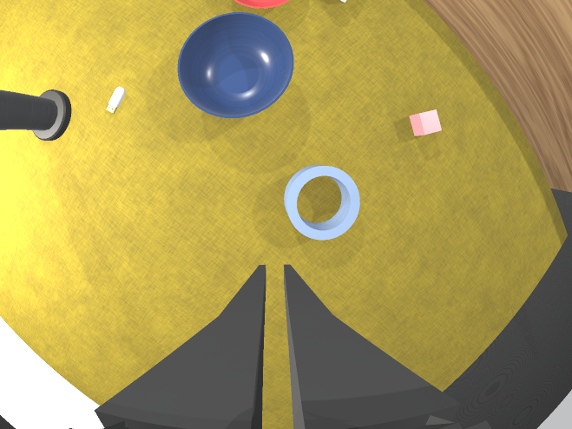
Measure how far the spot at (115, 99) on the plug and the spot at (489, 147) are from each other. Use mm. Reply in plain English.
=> Around 660 mm, point to point.
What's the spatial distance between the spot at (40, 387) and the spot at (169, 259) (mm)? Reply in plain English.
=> Close to 484 mm.
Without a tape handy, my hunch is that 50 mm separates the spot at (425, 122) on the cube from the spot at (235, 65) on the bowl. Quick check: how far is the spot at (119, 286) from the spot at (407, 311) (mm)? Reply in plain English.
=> approx 531 mm
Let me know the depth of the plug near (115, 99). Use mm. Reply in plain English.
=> The depth is 375 mm.
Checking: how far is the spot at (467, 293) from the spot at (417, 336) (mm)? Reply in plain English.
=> ~136 mm
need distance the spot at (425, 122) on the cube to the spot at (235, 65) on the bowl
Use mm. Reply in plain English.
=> I get 300 mm.
